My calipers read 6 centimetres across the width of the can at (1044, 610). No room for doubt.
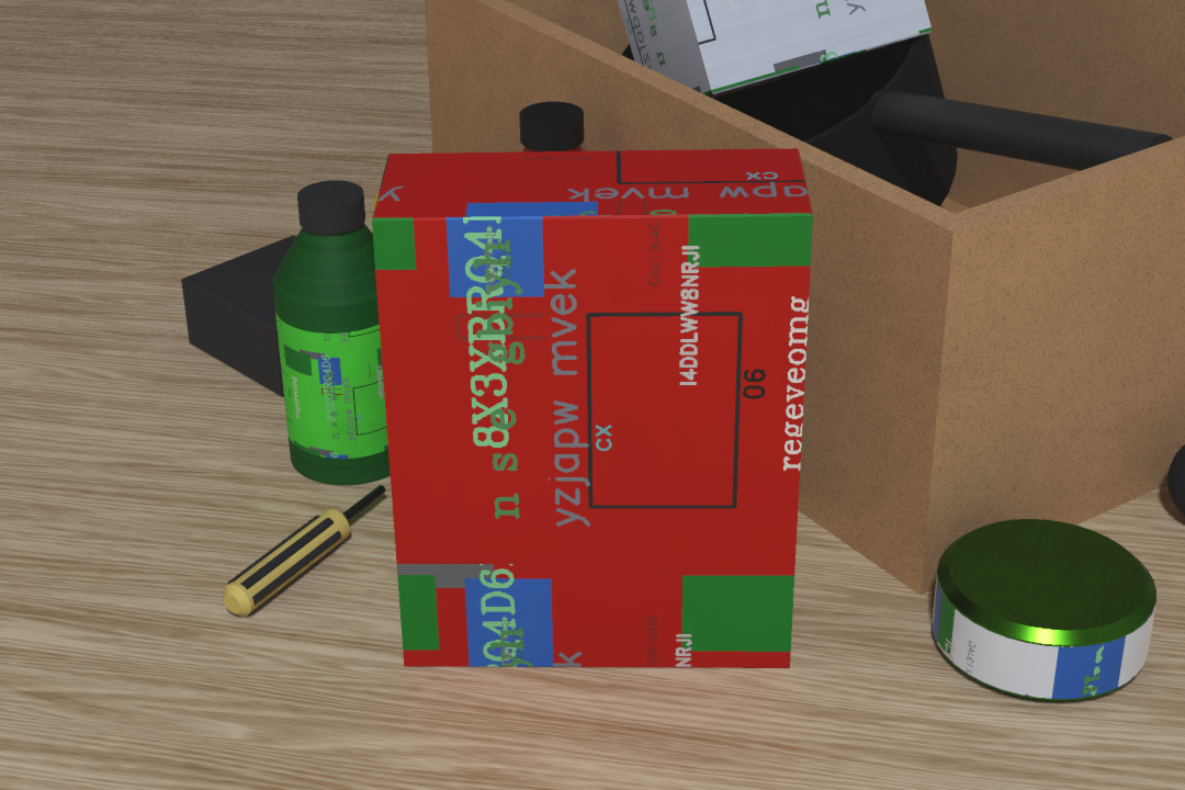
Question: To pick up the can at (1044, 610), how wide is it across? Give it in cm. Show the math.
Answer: Physical span ≈ 6.0 cm (as stated)
Answer: 6.0 cm
